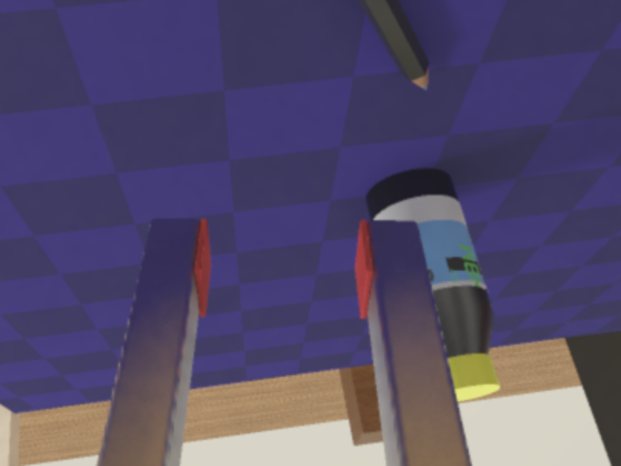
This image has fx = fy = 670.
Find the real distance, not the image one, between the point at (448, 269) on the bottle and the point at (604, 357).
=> roughly 183.8 cm
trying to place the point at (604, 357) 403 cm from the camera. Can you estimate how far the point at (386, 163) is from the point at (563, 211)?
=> They're about 14.1 cm apart.
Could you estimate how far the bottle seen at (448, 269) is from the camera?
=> The camera is 30.2 cm from the bottle seen at (448, 269).
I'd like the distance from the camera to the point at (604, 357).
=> The depth is 194.9 cm.
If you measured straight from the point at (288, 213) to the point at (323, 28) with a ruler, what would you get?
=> Close to 13.4 cm.
